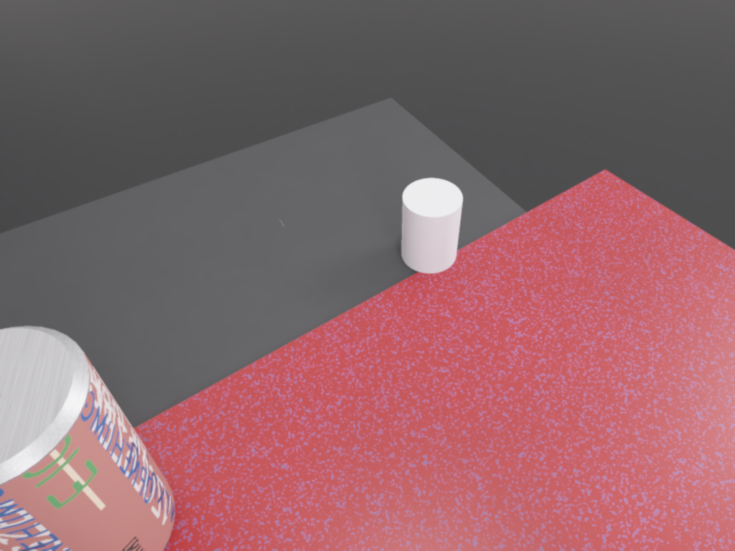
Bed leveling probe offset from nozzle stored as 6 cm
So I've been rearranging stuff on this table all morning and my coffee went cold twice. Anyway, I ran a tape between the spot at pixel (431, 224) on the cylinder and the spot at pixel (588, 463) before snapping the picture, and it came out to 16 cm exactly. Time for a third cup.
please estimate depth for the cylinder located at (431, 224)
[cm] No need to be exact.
Approx. 37 cm
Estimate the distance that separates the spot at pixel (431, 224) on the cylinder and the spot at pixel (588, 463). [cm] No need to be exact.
16 cm
